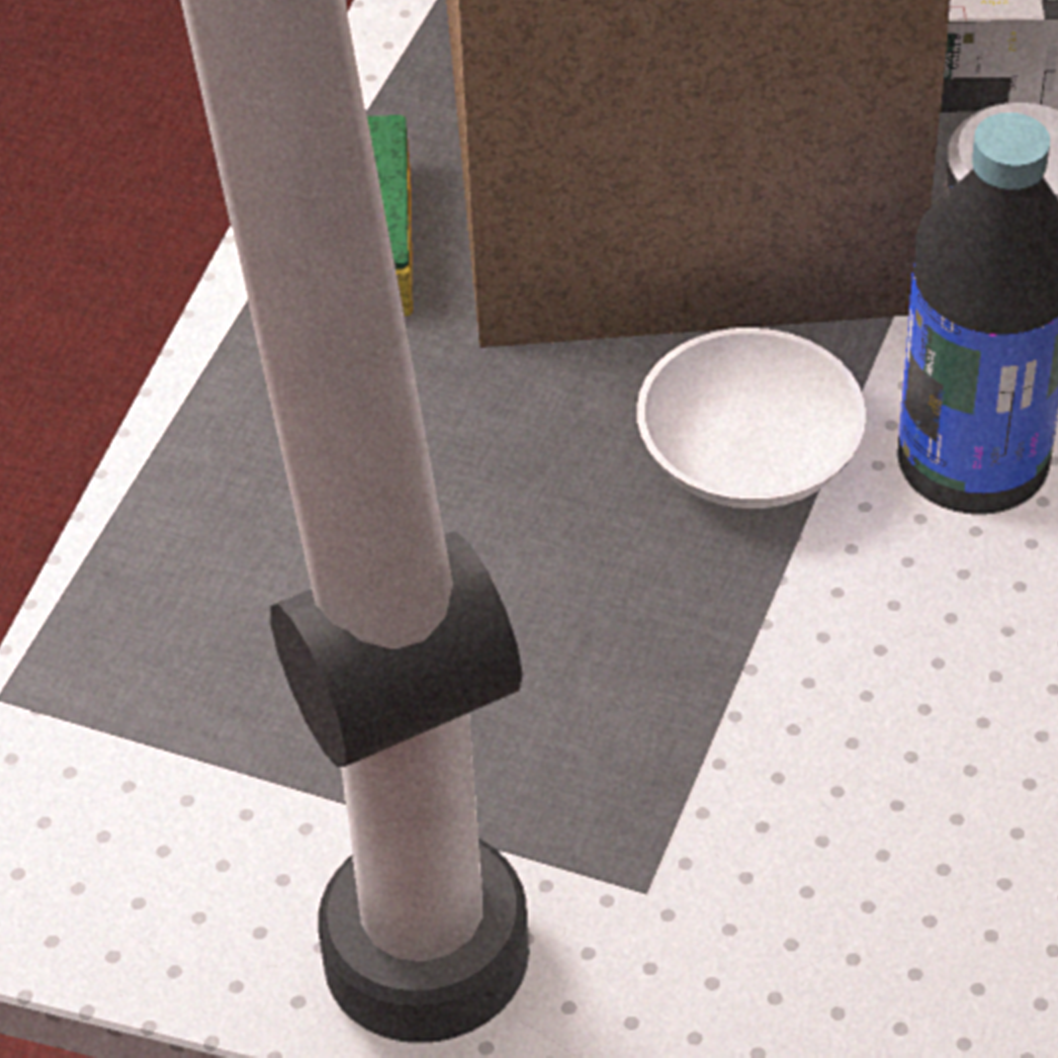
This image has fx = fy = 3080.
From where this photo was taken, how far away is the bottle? 1.24 m.
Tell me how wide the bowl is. 0.1 m.
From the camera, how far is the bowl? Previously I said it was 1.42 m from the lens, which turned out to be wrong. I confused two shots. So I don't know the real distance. 1.35 m.
